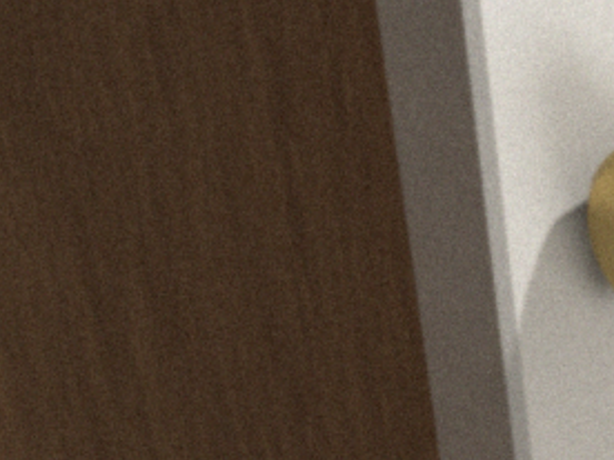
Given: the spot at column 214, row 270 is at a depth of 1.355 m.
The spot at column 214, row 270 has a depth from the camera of 1.355 m.
